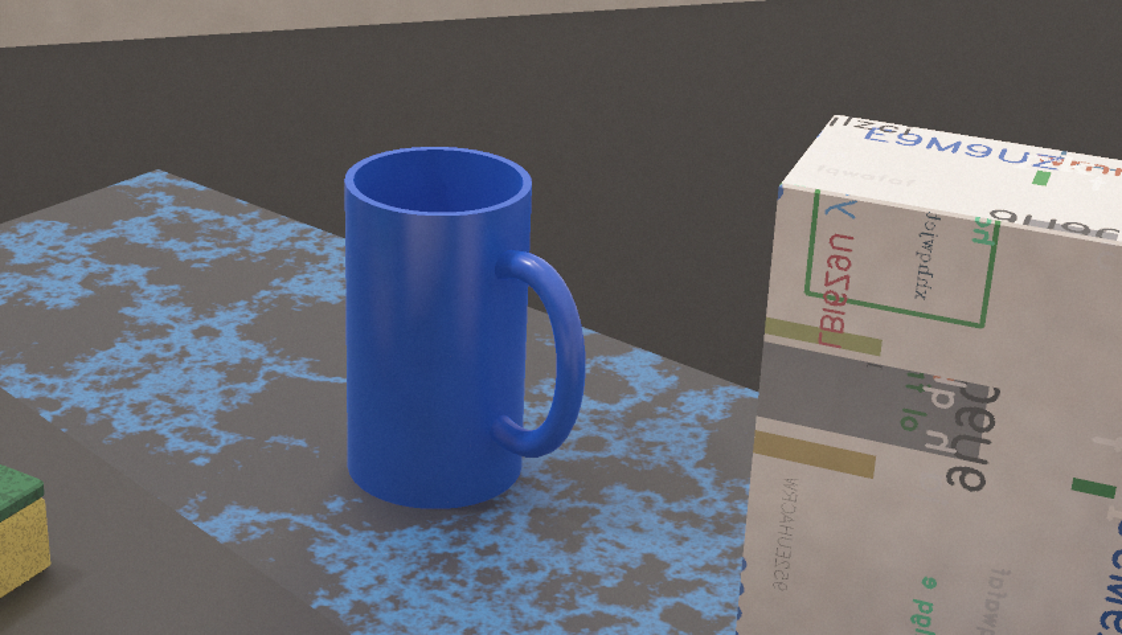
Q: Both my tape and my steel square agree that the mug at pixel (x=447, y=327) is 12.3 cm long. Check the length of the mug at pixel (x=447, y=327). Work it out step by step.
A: True span ≈ 12.3 cm, as given
So the length is 12.3 cm.
